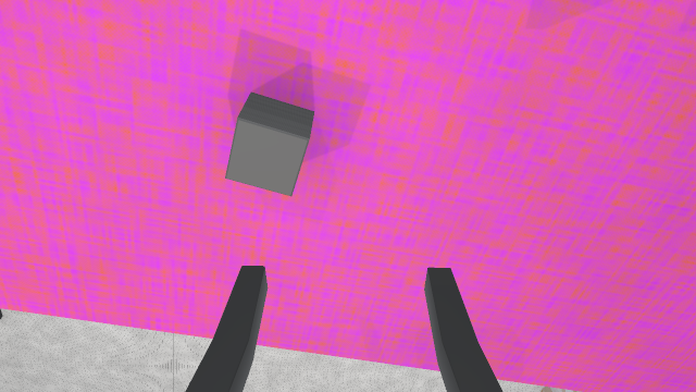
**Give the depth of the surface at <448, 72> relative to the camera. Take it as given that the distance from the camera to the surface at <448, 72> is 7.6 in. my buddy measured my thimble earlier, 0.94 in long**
7.6 in

